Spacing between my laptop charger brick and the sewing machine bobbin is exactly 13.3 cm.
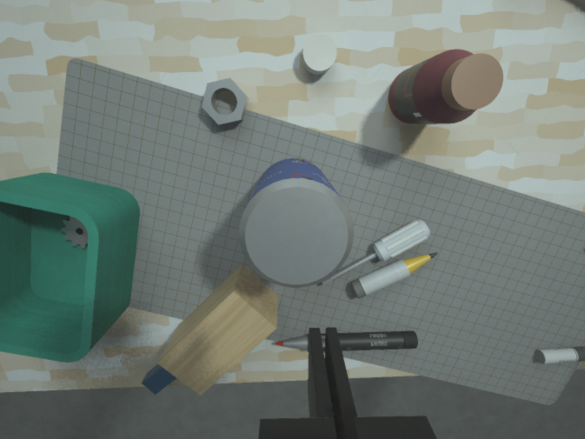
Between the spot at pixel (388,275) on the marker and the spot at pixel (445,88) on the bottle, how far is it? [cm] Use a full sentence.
Measured in 3D, the distance from the spot at pixel (445,88) on the bottle to the spot at pixel (388,275) on the marker is 17.1 centimetres.
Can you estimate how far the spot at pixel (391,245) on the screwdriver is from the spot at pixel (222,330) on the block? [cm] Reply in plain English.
Straight-line distance, the spot at pixel (222,330) on the block to the spot at pixel (391,245) on the screwdriver: 16.4 centimetres.
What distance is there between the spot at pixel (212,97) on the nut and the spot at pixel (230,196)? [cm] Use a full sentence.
In the real scene, the spot at pixel (212,97) on the nut and the spot at pixel (230,196) are separated by 8.4 centimetres, point to point.
